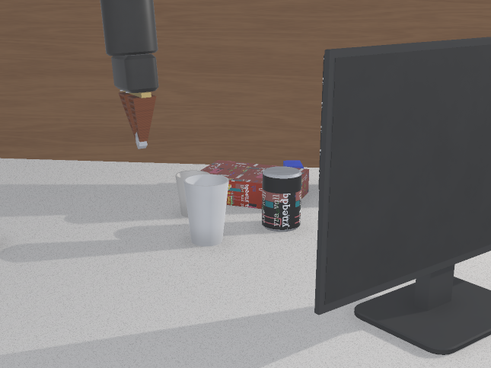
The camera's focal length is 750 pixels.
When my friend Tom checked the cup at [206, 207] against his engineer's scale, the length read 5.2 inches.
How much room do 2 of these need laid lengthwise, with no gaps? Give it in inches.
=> 10.4
